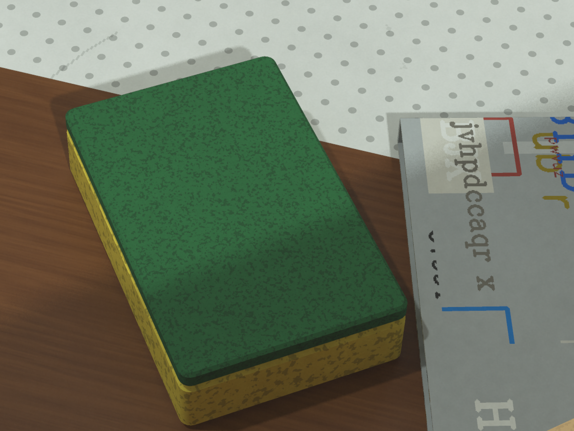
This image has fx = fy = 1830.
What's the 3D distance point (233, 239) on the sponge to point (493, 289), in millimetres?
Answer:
That's roughly 77 millimeters.
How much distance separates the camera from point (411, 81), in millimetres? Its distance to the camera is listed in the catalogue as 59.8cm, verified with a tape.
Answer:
No need to estimate: it's 598 millimeters.
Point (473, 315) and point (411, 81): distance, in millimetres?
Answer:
I get 104 millimeters.
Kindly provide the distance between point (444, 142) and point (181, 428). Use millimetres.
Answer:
Straight line: 126 millimeters.
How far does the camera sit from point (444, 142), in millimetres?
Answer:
The depth is 566 millimeters.
